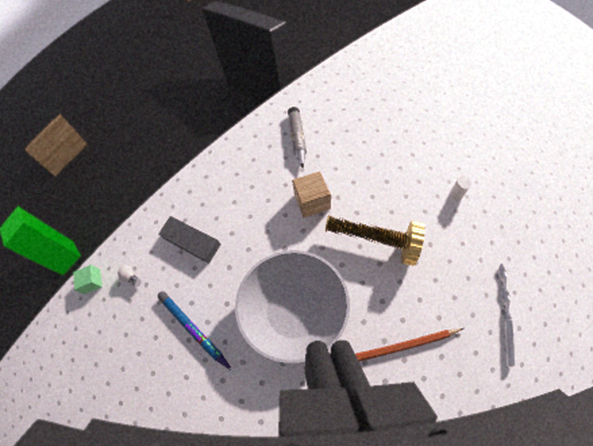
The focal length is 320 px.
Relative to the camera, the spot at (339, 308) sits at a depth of 31.7cm.
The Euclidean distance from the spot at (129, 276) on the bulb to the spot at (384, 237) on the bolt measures 30.2cm.
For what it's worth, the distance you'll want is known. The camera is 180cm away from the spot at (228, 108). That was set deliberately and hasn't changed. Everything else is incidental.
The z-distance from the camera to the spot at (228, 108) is 180cm.
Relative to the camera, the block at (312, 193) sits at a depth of 36.5cm.
